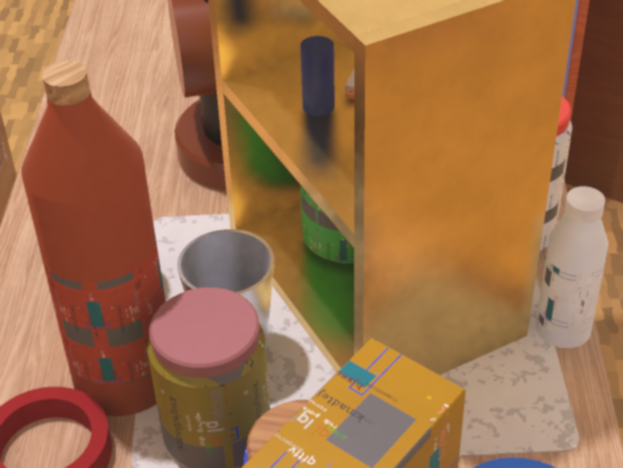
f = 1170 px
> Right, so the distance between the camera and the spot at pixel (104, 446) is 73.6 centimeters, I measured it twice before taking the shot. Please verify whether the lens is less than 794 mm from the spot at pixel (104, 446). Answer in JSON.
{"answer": true}
